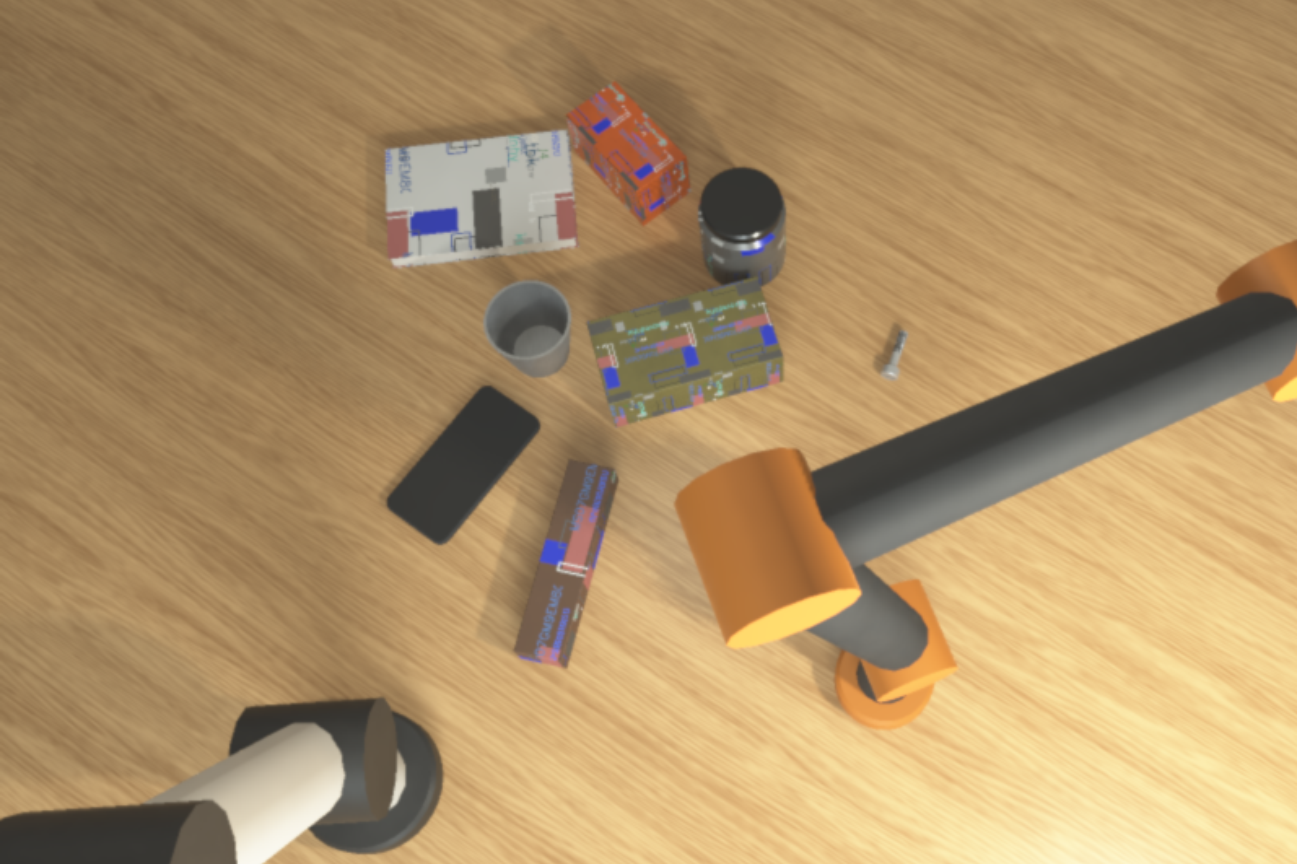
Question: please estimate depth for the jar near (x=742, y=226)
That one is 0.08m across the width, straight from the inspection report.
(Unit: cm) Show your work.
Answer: Real size = 8.0 cm (from the question)
Endpoints: (700, 226), (785, 226)
Size in the image = 785 - 700 = 85 px
Focal length ≈ 1340 px
Depth = focal length × real size / size in the image = 1340 × 8.0 / 85 = 126.1 cm
